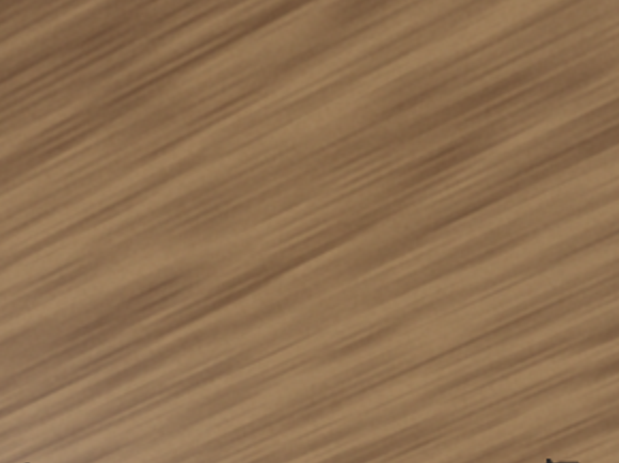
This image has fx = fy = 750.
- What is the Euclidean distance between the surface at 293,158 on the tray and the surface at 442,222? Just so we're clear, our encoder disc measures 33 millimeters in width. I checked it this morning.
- Measured in 3D, the distance from the surface at 293,158 on the tray to the surface at 442,222 is 34 millimeters.
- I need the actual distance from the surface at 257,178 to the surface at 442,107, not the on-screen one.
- Going straight from the surface at 257,178 to the surface at 442,107 covers 40 millimeters.
